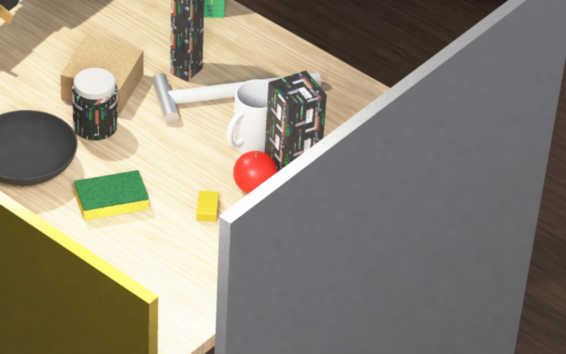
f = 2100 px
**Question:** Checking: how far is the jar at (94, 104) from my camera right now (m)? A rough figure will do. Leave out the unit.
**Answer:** 3.6

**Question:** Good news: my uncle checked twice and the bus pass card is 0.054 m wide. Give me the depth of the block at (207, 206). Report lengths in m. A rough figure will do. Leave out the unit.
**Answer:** 3.5

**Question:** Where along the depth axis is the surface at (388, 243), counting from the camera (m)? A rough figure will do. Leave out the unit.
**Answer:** 3.2

